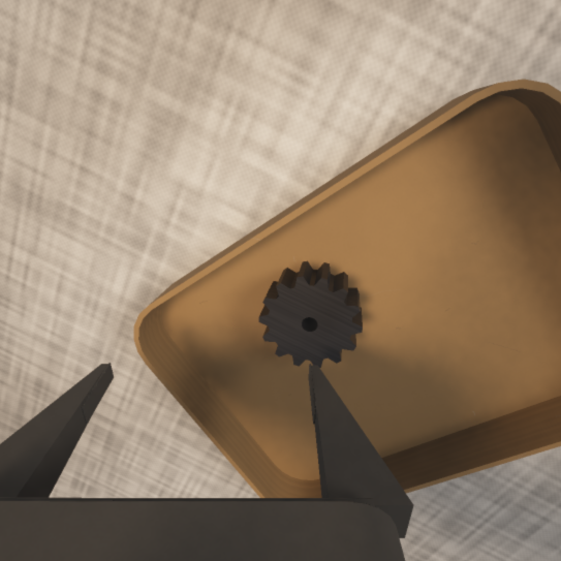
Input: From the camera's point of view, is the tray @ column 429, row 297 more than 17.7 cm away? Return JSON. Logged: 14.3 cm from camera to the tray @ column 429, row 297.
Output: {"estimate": false}
